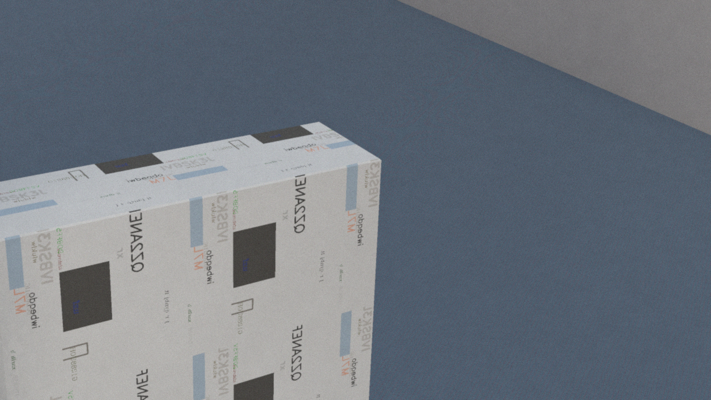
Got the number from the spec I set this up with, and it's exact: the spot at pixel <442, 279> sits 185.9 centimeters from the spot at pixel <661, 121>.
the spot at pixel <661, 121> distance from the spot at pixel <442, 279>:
185.9 centimeters
